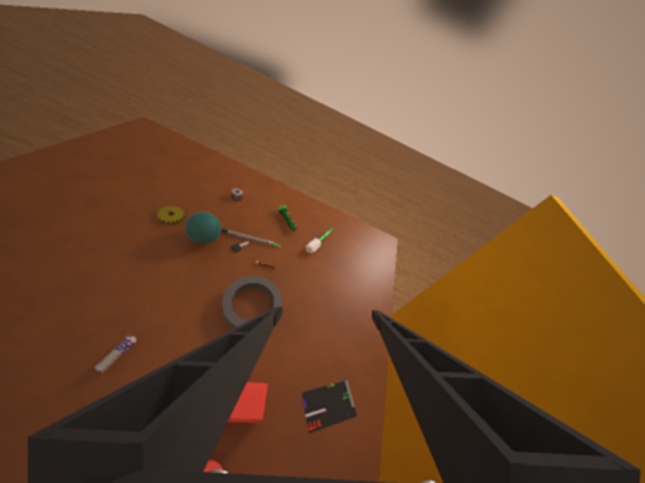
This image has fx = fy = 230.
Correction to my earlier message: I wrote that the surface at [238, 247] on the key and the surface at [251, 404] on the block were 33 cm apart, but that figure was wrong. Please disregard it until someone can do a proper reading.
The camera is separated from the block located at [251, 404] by 30 cm.
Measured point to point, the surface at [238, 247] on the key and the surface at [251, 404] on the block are 31 cm apart.
